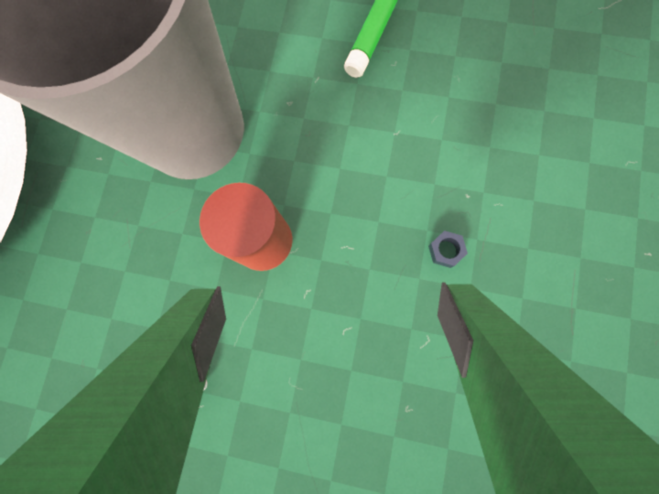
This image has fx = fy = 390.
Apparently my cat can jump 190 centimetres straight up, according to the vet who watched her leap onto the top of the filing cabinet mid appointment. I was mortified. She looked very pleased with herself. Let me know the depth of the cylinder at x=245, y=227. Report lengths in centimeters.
Close to 13.1 centimetres.

